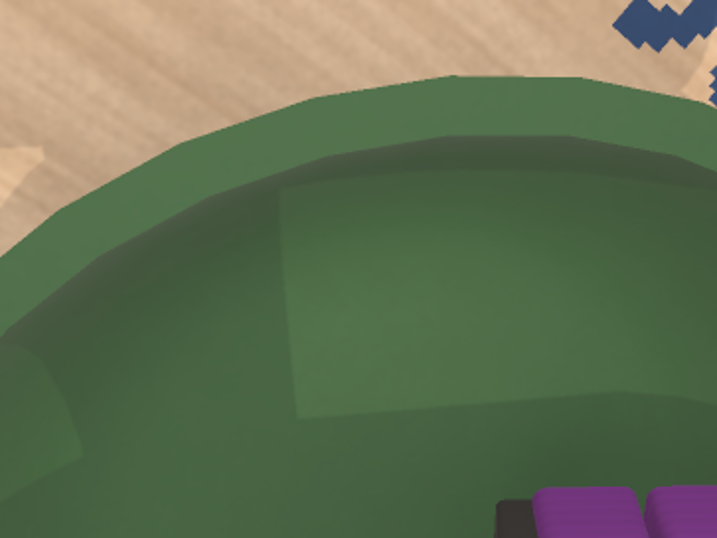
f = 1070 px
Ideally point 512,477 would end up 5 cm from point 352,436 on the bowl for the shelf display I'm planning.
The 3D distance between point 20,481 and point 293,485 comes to 2.2 cm.
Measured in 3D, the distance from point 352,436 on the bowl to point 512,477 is 1.5 cm.
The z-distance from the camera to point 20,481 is 7.3 cm.
